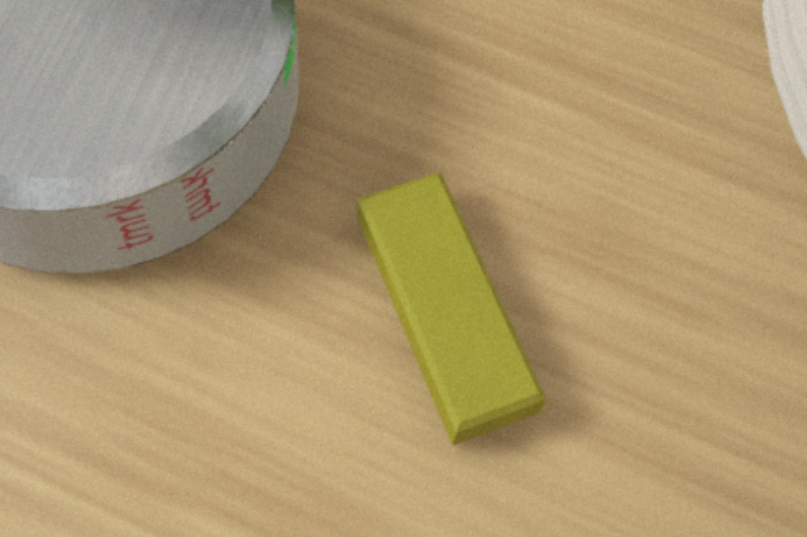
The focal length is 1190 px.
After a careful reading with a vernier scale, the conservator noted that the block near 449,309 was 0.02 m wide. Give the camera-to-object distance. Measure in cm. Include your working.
True size = 2.0 cm (as stated)
Edge pixels: (403, 325), (494, 287)
Size in pixels = √((494 − 403)² + (325 − 287)²) = 99 px
Depth = focal length × true size ÷ size in pixels = 1190 × 2.0 ÷ 99 = 24.0 cm
